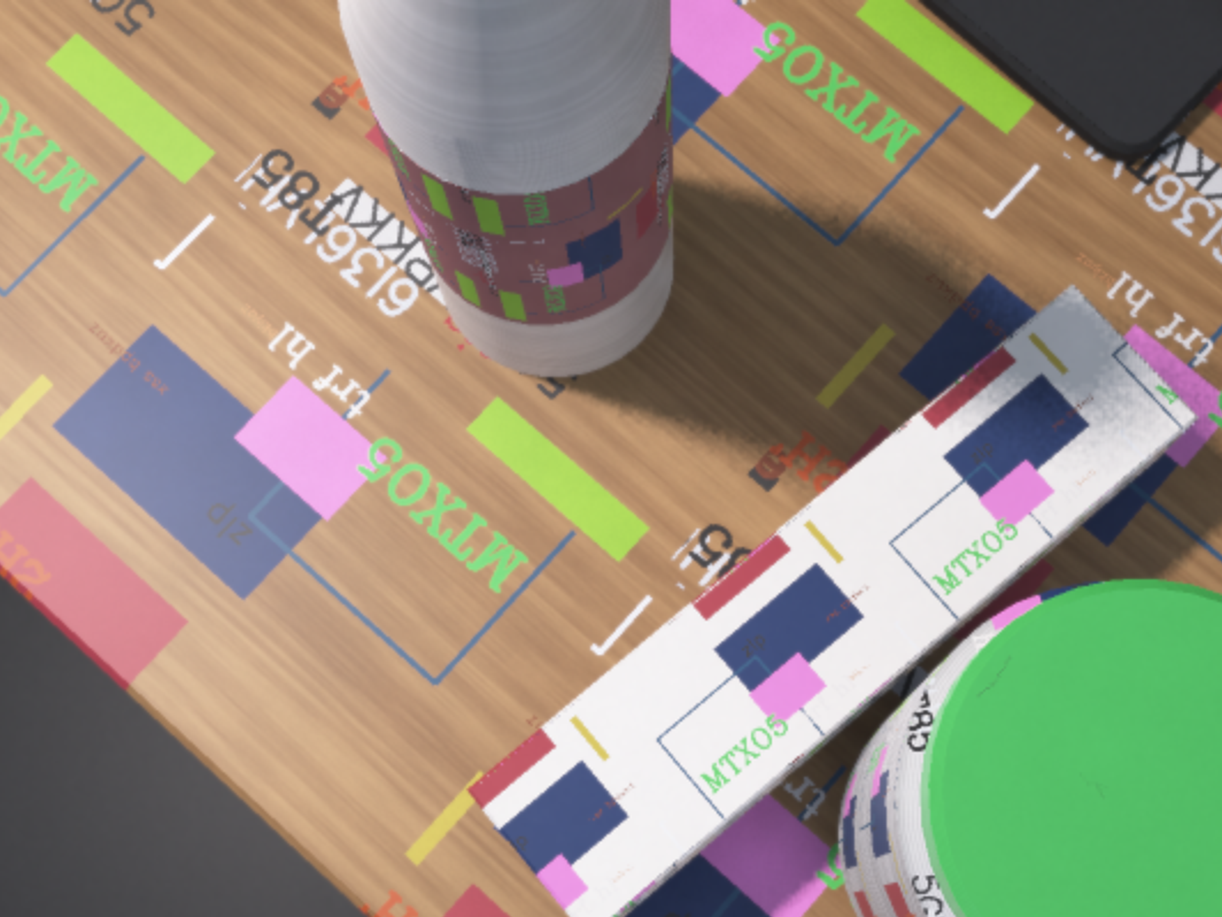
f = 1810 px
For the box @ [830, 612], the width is 4.2 cm.
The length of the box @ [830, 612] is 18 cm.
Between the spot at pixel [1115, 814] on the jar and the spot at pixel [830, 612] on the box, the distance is 12.3 cm.
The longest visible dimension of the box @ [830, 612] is 18 cm.
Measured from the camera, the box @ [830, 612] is 40.5 cm away.
